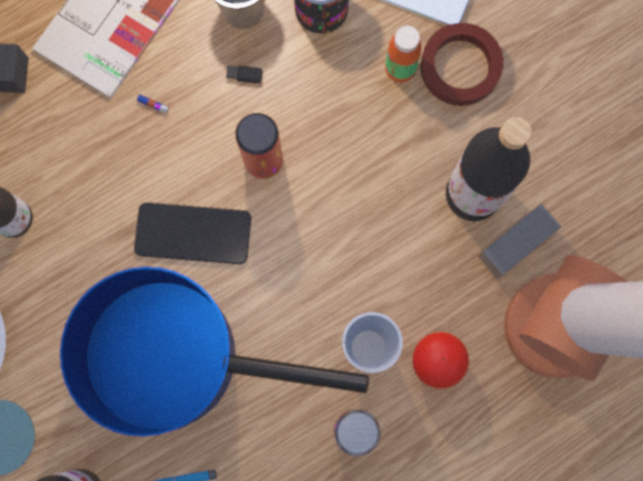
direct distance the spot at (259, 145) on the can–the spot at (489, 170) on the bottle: 280 mm.
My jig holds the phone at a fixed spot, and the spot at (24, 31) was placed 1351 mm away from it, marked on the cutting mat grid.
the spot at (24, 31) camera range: 1351 mm.
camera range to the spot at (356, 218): 1304 mm.
